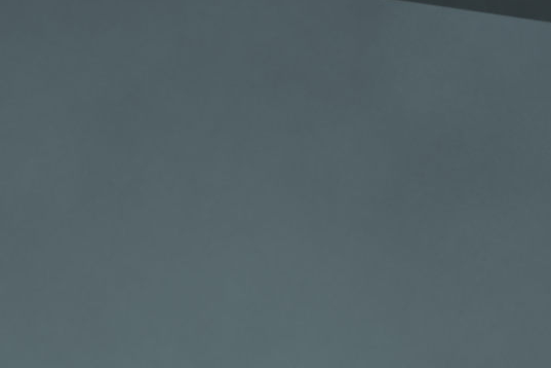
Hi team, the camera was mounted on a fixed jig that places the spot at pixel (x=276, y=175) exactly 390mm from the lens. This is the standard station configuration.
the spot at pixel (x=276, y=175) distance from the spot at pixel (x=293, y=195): 6mm
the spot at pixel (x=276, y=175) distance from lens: 390mm
